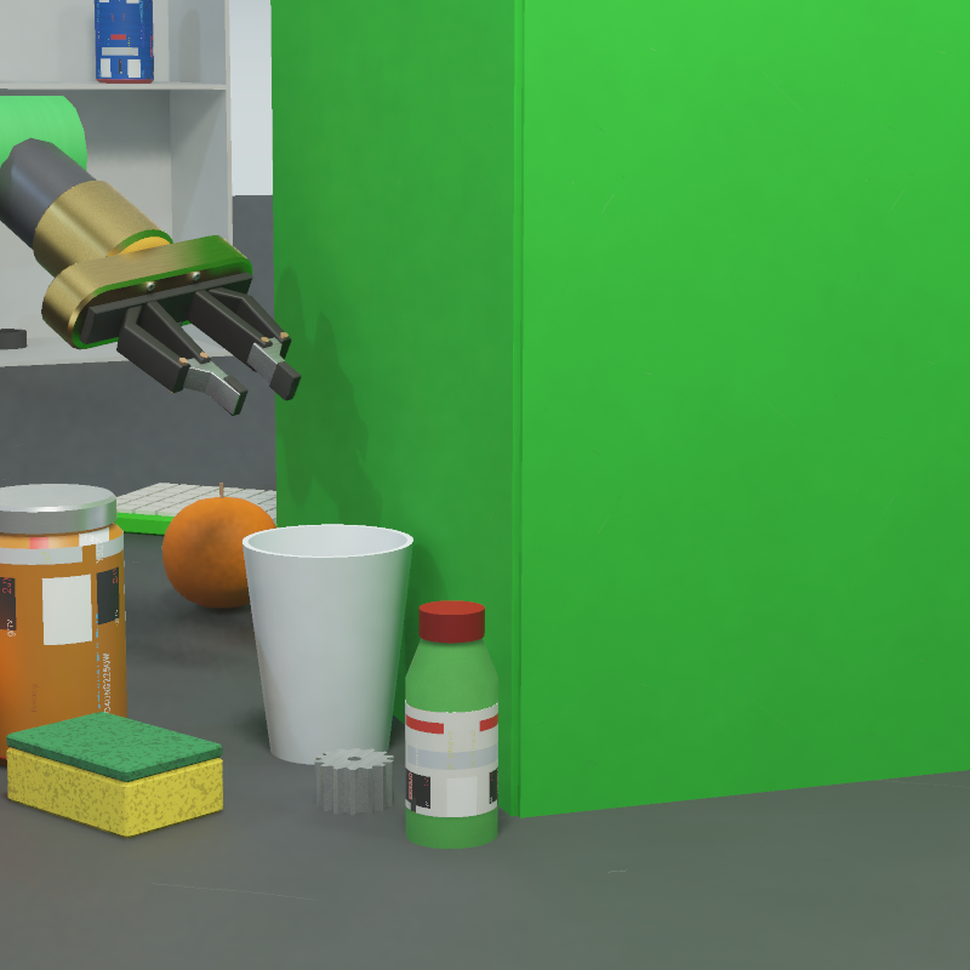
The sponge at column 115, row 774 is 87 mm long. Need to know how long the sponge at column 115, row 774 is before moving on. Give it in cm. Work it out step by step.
Real size: about 8.7 cm, as given
There's nothing to calculate: the length is 8.7 cm.
